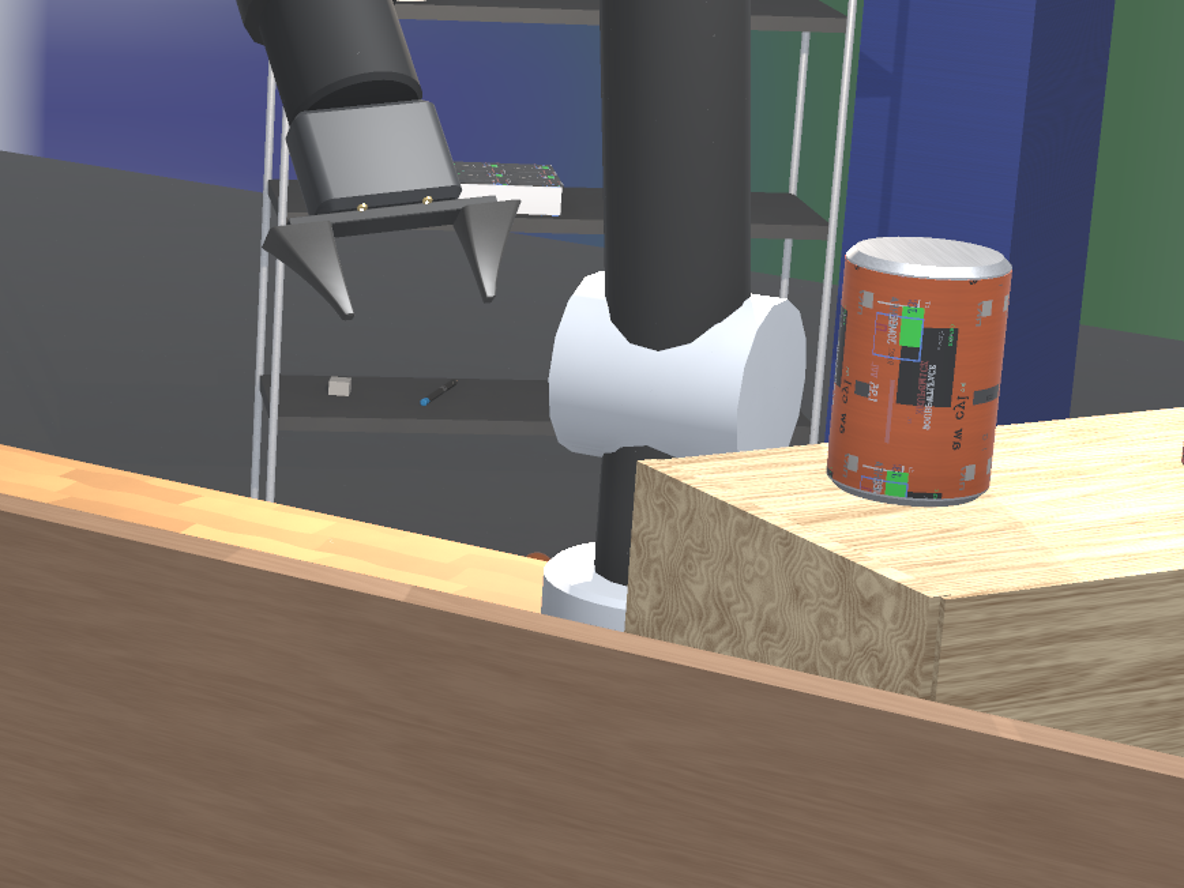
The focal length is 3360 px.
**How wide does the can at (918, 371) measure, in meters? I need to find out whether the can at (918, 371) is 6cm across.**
0.07

